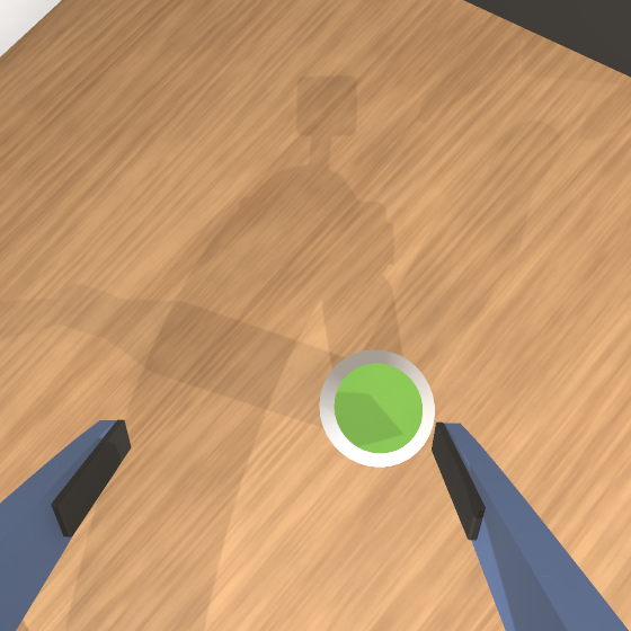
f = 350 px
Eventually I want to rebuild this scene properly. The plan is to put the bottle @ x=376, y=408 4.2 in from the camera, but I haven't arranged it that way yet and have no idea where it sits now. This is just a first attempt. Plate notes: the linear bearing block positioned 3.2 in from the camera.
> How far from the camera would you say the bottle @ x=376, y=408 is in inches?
4.8 in
